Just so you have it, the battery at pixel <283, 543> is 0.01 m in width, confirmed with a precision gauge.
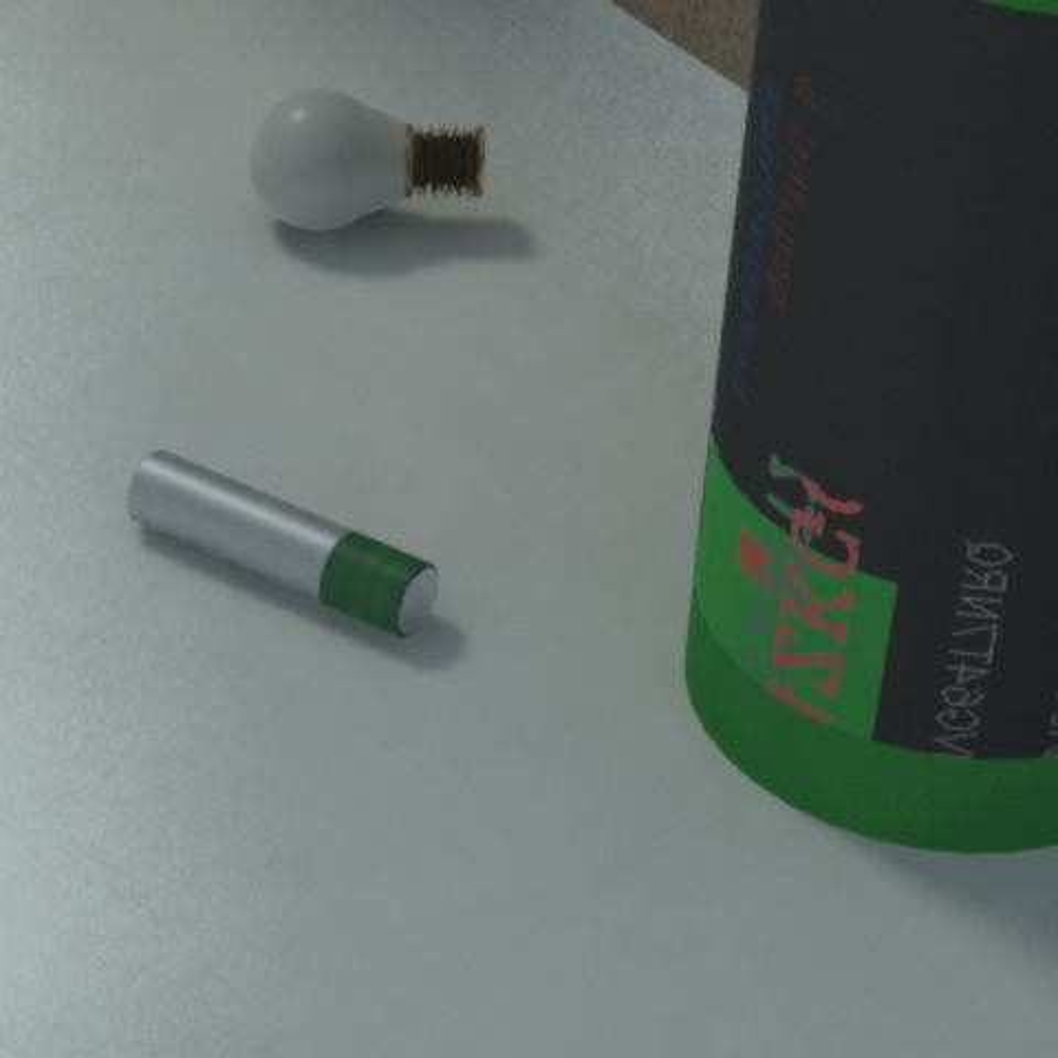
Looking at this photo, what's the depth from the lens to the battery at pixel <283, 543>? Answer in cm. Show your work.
Real size ≈ 1.0 cm (as stated)
Opposite edges: (267, 577), (297, 507)
Size in pixels = sqrt((297 - 267)^2 + (577 - 507)^2) = 76 px
Focal length ≈ 2990 px
Depth = focal length * real size / size in pixels = 2990 * 1.0 / 76 = 39.3 cm
